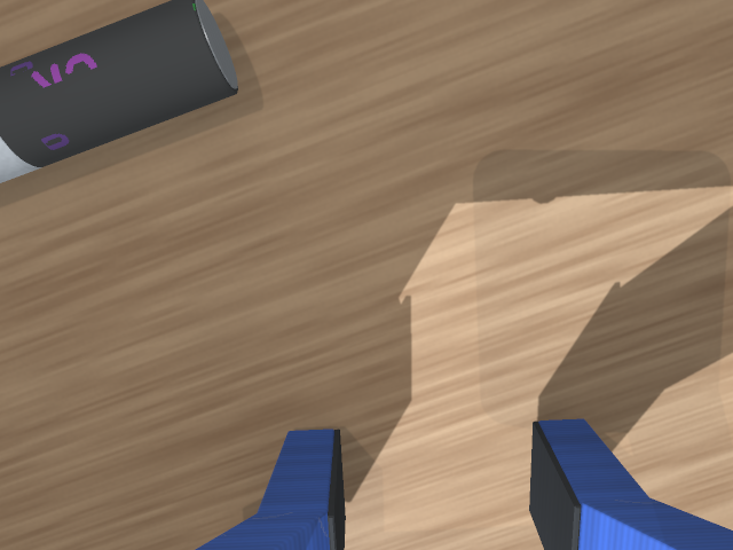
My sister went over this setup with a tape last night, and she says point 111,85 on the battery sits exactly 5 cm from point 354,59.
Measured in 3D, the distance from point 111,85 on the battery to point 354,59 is 5 cm.
